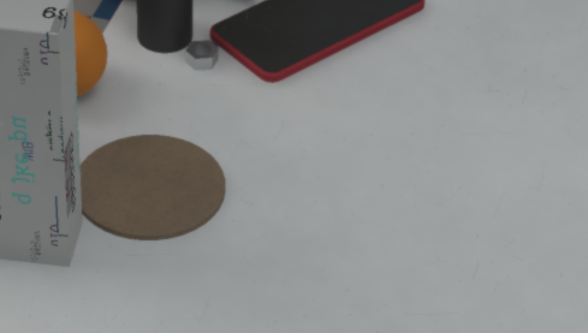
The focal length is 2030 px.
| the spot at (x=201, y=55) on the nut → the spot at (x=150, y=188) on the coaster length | 5.1 in. |
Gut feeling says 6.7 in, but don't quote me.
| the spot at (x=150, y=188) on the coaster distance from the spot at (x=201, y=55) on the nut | 5.1 in. |
